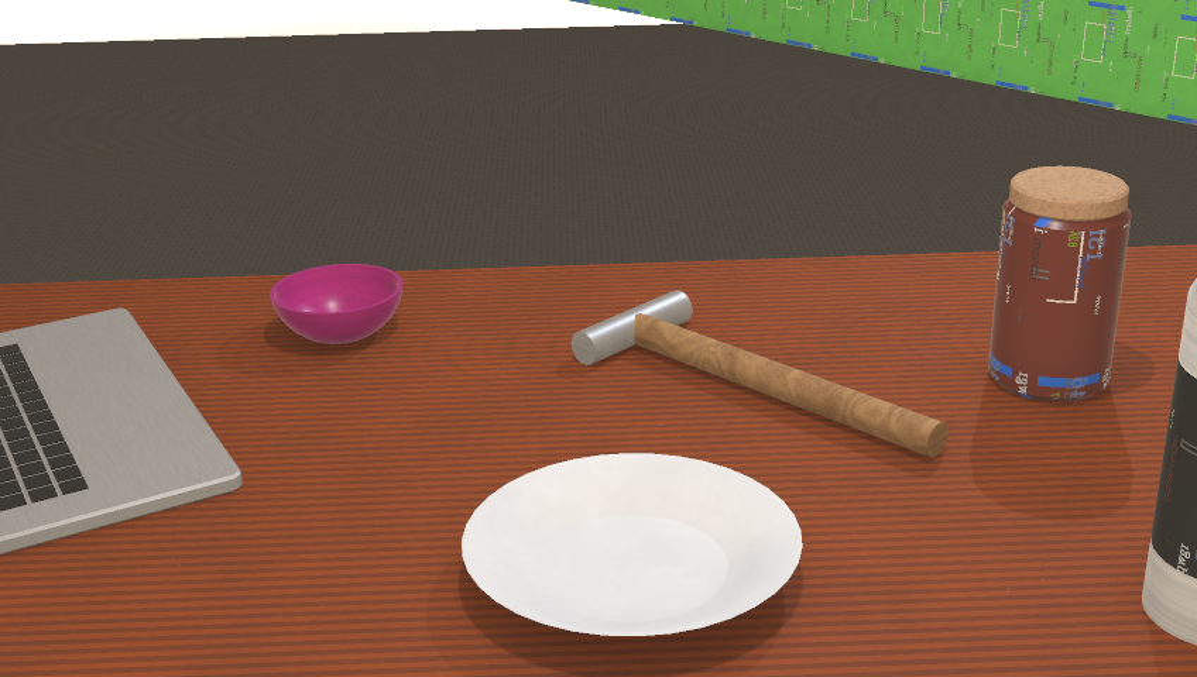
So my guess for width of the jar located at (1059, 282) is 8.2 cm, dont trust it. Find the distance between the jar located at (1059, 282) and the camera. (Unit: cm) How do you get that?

Actual size ≈ 8.3 cm
Edge pixels: (997, 275), (1120, 291)
Size in pixels = √((1120 - 997)² + (291 - 275)²) = 124 px
Focal length ≈ 1470 px
Depth = focal length · actual size / size in pixels = 1470 · 8.3 / 124 = 98.4 cm
